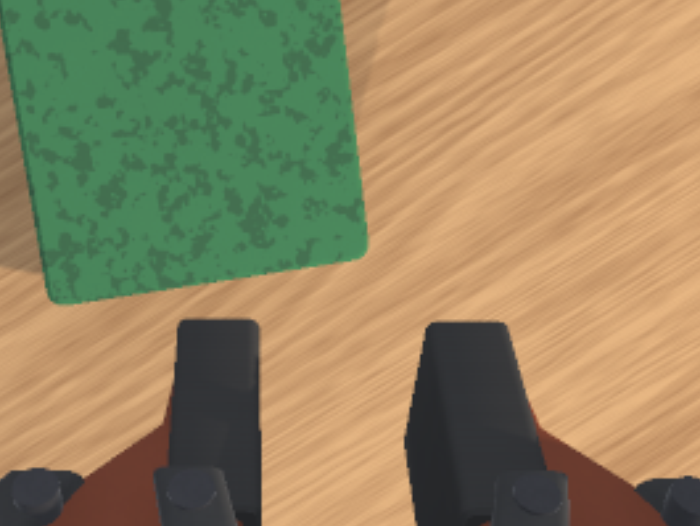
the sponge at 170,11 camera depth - 17.2 centimetres.
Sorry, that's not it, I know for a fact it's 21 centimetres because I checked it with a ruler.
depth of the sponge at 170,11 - 21 centimetres.
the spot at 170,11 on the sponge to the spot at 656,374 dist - 17.8 centimetres.
